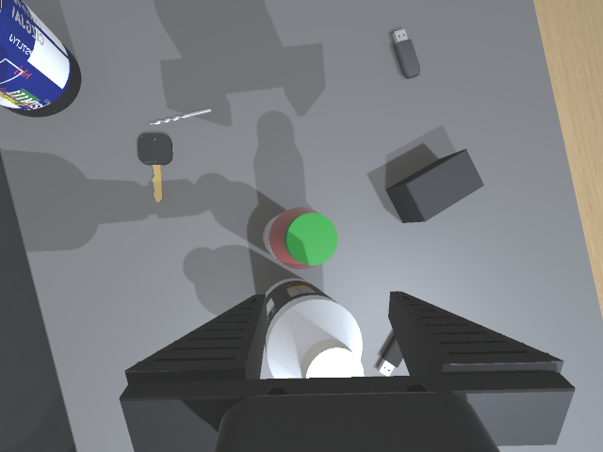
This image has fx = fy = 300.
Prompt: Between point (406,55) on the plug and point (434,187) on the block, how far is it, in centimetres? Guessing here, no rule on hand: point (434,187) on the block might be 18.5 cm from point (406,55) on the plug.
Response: 13.8 cm

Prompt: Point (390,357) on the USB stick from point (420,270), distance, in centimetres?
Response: 8.9 cm

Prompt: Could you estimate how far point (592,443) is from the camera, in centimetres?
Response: 33.9 cm

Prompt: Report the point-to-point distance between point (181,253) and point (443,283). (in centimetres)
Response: 25.6 cm

